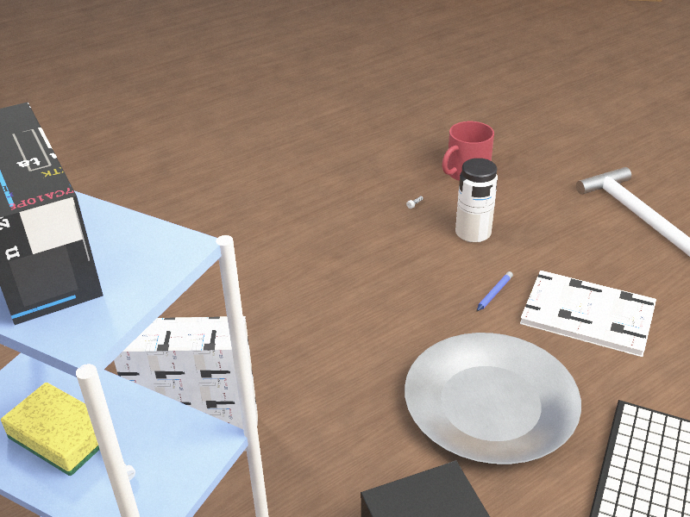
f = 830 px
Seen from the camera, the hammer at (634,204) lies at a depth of 1513 mm.
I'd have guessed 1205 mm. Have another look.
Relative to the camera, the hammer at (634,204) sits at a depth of 1513 mm.
